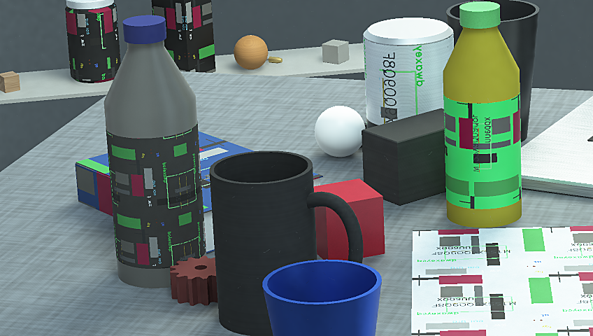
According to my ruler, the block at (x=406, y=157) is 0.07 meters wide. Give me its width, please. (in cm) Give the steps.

Physical span = 7.0 cm (as stated)
No estimate is needed, so the answer is 7.0 cm.
